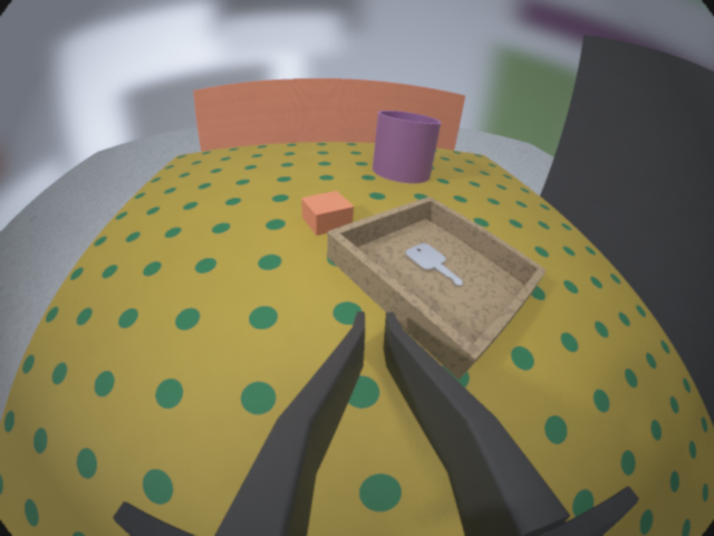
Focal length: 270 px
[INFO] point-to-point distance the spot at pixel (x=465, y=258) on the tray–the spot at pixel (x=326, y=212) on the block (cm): 12
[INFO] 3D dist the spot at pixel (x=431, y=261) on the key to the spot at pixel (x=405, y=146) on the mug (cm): 17
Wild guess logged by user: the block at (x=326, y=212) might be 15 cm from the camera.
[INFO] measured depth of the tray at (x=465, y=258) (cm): 22
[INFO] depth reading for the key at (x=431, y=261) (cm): 20
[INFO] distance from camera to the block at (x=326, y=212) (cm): 22
